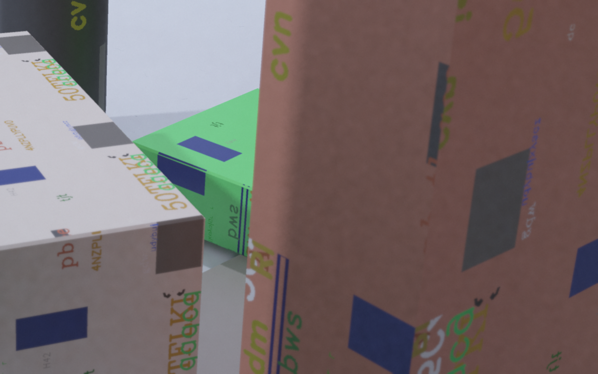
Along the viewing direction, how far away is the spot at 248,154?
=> 52.9 cm
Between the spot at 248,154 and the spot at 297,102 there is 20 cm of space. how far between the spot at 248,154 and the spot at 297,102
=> 20 cm
